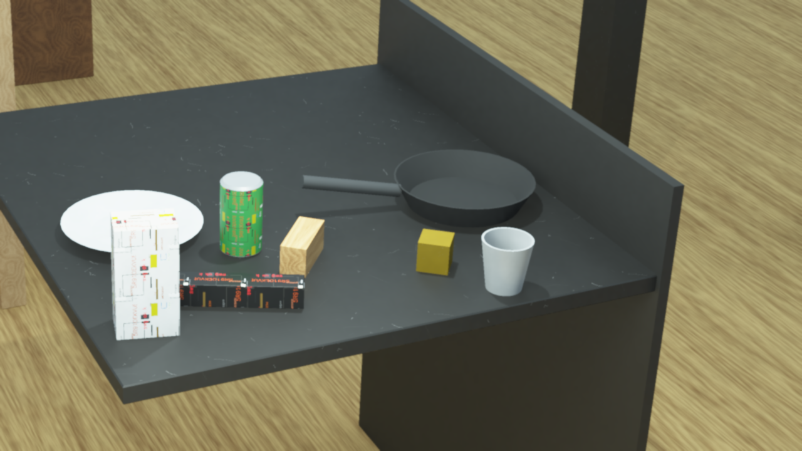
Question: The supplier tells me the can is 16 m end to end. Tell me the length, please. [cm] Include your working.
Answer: 16 m can't be right, so I'll go by the picture.
Depth ≈ 251.3 cm
Edge pixels: (241, 171), (241, 257)
Span in pixels = 257 - 171 = 86 px
Focal length ≈ 1620 px
True span = depth · span in pixels / focal length = 251.3 · 86 / 1620 = 13.3 cm
